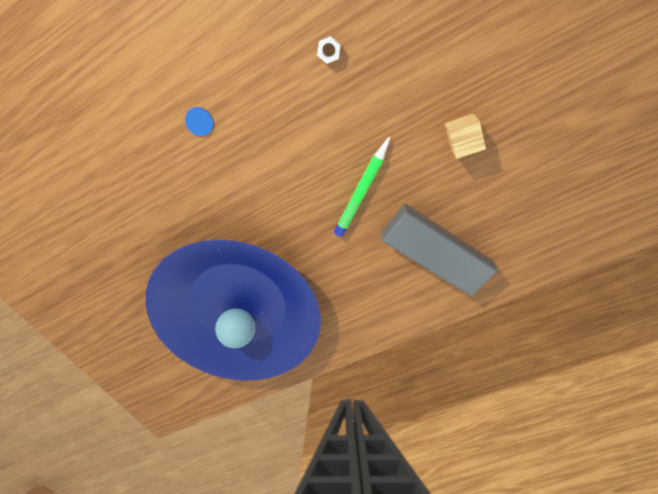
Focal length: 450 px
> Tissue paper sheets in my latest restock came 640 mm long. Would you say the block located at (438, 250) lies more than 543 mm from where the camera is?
No
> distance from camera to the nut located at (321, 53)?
Approx. 343 mm
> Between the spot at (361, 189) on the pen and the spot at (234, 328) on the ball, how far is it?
Approx. 184 mm
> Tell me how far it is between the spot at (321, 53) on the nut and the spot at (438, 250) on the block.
Approx. 193 mm
